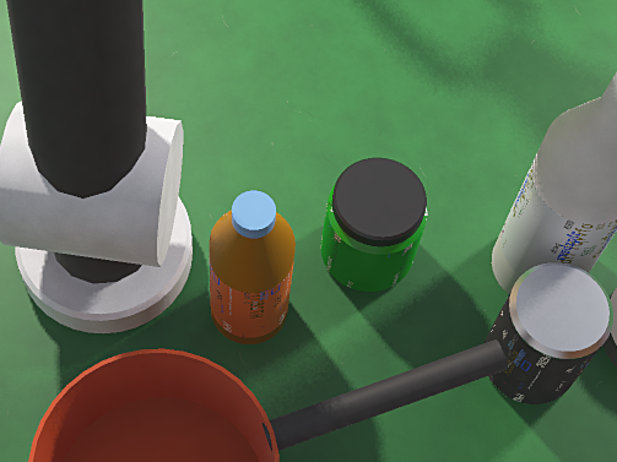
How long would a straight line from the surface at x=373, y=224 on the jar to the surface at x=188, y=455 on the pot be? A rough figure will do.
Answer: 22 centimeters
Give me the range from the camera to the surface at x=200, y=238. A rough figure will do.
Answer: 101 centimeters
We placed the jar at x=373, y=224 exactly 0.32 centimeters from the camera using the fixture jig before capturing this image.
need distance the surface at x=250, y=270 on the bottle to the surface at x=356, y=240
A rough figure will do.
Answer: 11 centimeters
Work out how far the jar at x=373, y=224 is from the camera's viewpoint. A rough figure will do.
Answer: That 0.32 centimeters doesn't fit this picture. I'd estimate 91 centimeters.
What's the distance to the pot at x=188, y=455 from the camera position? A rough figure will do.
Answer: 92 centimeters
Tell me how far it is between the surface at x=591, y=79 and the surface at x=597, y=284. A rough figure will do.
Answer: 28 centimeters
